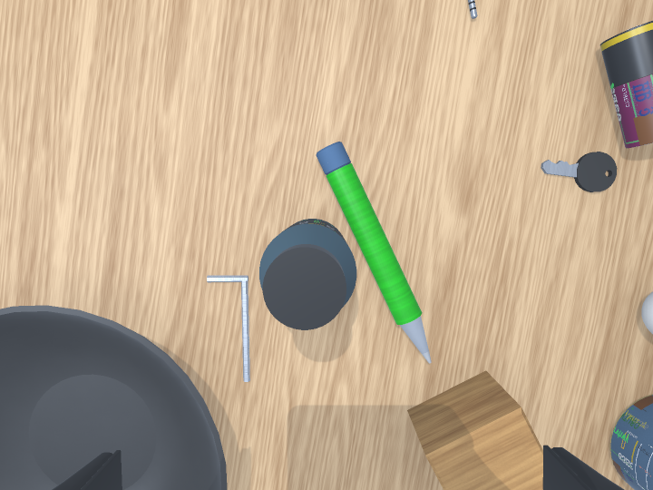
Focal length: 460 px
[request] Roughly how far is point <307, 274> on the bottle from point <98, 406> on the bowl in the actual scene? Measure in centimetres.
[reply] approx. 20 cm
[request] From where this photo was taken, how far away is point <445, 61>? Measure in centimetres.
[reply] approx. 27.1 cm
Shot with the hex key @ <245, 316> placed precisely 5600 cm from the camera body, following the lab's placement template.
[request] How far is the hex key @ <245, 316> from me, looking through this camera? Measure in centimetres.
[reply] 5600 cm can't be right. It looks like about 28.1 cm.
